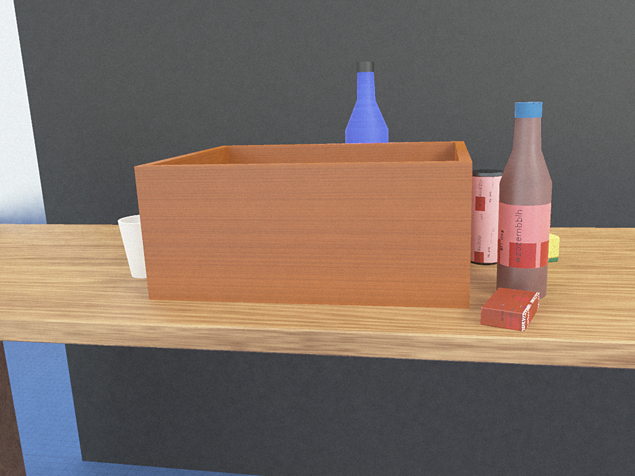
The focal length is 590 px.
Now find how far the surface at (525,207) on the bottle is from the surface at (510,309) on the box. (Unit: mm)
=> 129 millimeters
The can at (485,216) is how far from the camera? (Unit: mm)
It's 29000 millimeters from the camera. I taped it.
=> That 29000 millimeters doesn't fit this picture. I'd estimate 829 millimeters.
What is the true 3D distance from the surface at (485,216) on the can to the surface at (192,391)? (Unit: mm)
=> 1058 millimeters
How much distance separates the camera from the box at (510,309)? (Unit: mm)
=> 618 millimeters
